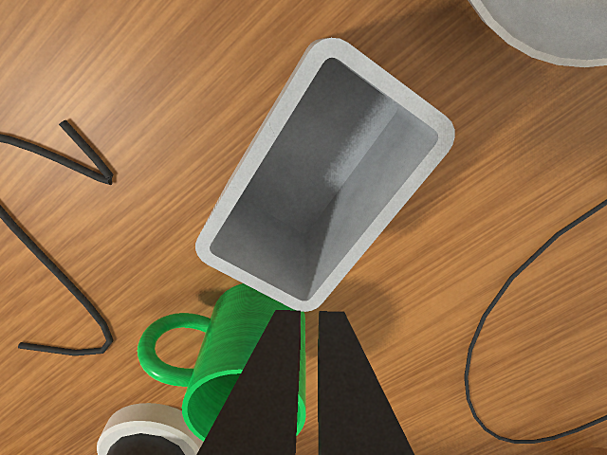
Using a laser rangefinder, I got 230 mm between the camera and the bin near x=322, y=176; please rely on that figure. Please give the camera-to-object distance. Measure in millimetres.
Based on your figure, 230 mm.
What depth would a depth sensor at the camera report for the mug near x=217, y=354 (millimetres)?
It's 210 mm away.
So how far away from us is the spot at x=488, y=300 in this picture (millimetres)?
274 mm.
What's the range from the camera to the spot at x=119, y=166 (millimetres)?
230 mm.
